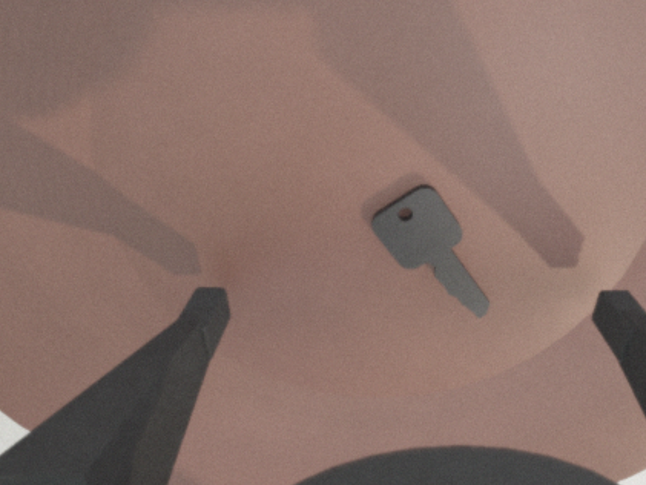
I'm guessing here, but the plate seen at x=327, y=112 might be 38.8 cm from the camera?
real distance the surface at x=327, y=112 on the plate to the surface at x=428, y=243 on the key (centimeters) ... 4.3
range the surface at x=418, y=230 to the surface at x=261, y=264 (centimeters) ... 4.5
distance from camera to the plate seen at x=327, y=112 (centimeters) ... 10.6
